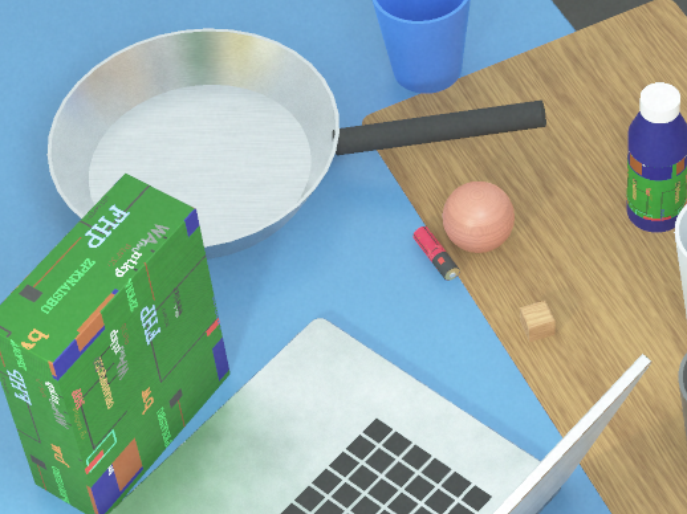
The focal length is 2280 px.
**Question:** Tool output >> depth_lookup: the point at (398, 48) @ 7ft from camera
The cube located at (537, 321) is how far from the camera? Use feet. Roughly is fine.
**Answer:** 6ft

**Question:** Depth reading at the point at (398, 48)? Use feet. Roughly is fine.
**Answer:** 7ft

